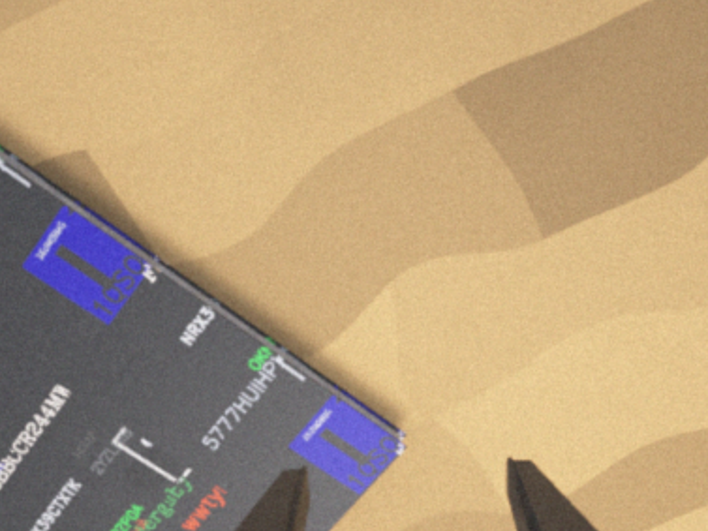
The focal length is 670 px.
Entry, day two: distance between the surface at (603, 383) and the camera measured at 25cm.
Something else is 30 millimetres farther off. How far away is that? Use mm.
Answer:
280
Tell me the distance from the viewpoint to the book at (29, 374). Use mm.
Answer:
250
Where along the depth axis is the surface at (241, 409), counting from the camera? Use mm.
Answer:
250
